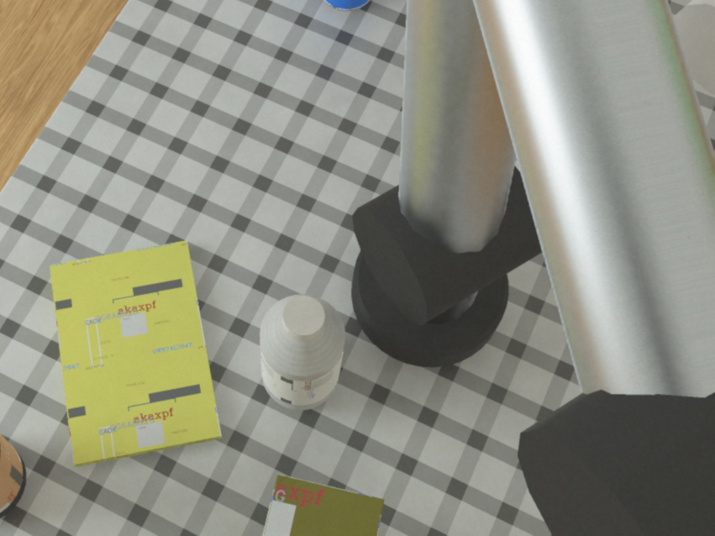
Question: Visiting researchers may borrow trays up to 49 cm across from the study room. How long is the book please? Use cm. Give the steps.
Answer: Depth ~ 92.0 cm
Opposite edges: (112, 254), (147, 452)
Size in the image = sqrt((147 - 112)**2 + (452 - 254)**2) = 201 px
Focal length ~ 1110 px
Real size = depth * size in the image / focal length = 92.0 * 201 / 1110 = 16.7 cm
